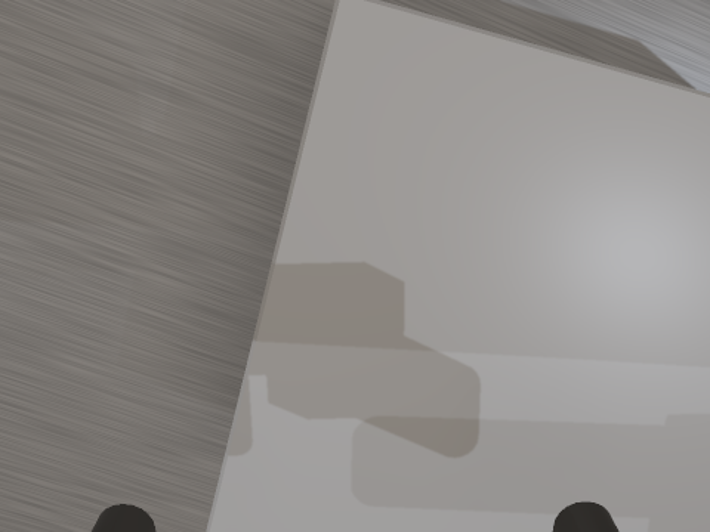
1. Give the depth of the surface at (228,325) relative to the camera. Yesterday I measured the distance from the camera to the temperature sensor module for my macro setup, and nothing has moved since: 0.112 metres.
0.239 metres.
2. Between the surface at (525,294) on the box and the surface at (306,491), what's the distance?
0.066 metres.
